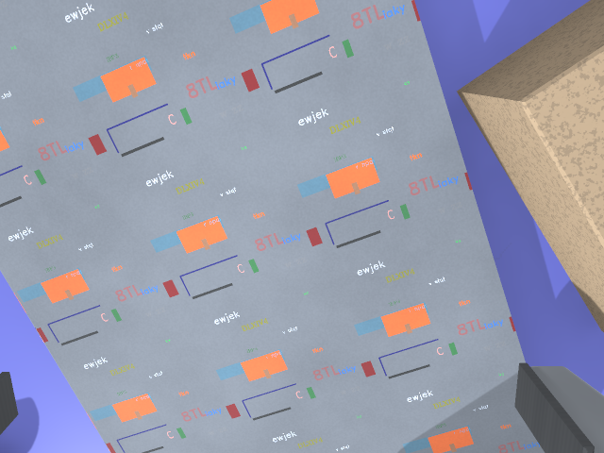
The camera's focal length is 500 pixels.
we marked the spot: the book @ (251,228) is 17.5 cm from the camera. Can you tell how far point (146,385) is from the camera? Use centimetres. approx. 19.7 cm
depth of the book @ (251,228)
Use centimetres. 17.5 cm
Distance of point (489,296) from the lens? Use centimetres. approx. 17.8 cm
